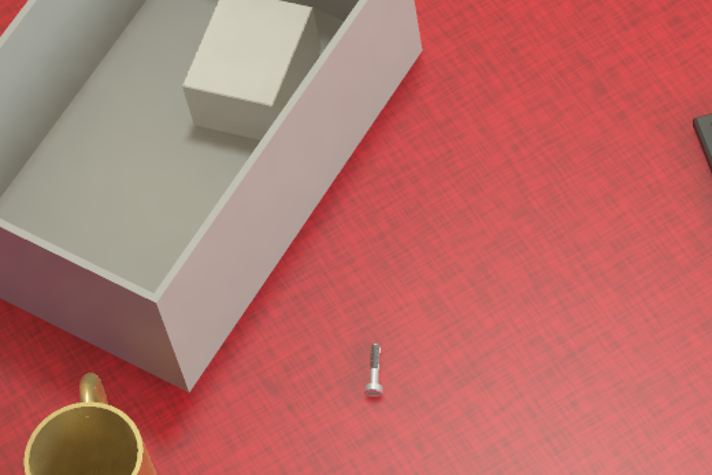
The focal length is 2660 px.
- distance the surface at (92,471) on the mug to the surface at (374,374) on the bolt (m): 0.19
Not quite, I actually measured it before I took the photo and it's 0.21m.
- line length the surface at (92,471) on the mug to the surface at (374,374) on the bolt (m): 0.21
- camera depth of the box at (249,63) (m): 1.97
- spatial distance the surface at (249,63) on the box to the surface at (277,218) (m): 0.13
